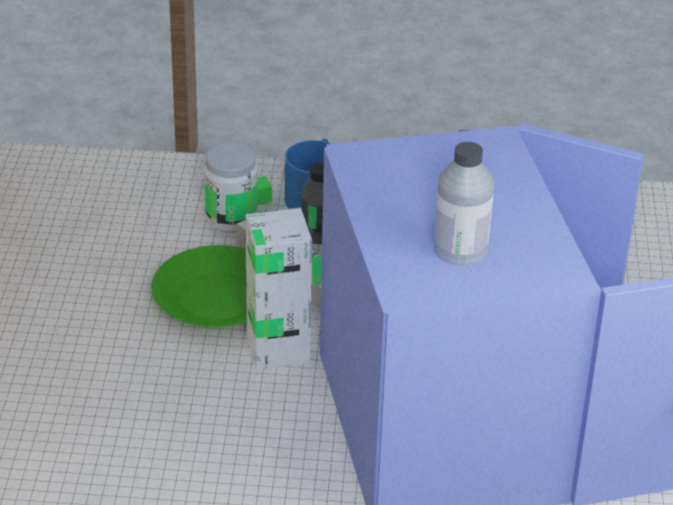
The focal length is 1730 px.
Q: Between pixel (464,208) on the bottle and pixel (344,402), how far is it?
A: around 1.3 feet
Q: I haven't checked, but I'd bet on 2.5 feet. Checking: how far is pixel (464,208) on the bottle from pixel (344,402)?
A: around 1.3 feet
